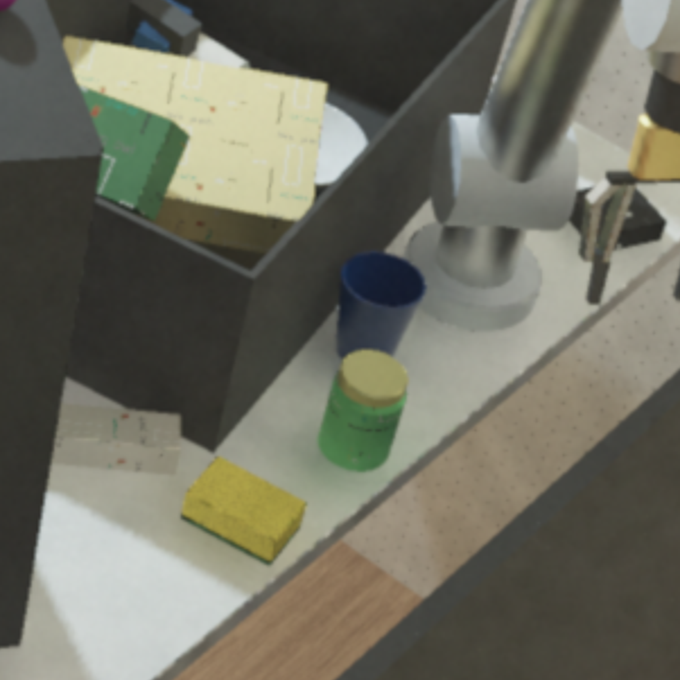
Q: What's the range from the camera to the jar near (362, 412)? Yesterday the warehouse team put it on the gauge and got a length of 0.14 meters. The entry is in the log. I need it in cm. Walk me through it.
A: True span ≈ 14.0 cm (given)
Endpoints: (347, 469), (379, 354)
Apparent span = √((379 - 347)² + (469 - 354)²) = 119 px
Focal length ≈ 2320 px
Distance from the camera = focal length × true span / apparent span = 2320 × 14.0 / 119 = 272.9 cm
